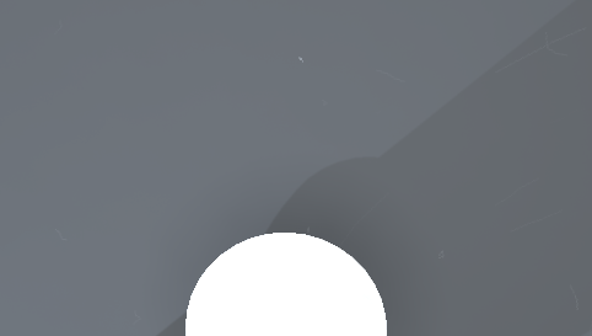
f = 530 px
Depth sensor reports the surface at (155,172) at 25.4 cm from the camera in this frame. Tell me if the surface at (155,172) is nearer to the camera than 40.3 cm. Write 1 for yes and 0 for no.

1

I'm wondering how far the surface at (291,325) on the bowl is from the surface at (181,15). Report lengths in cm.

15.2

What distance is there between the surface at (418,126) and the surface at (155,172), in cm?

12.5

